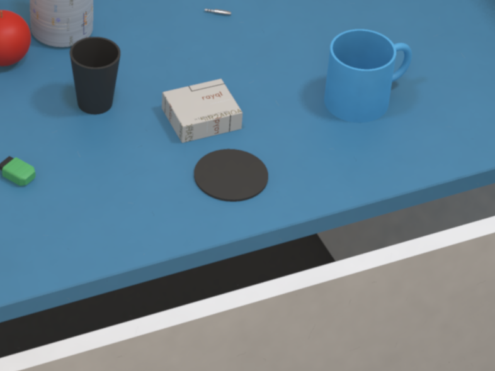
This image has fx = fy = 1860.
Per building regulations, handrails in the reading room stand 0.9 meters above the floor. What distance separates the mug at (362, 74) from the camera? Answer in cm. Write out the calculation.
Actual size ~ 8.8 cm
Edge pixels: (328, 63), (390, 88)
Size in pixels = sqrt((390 - 328)**2 + (88 - 63)**2) = 67 px
Depth = focal length * actual size / size in pixels = 1860 * 8.8 / 67 = 244.3 cm
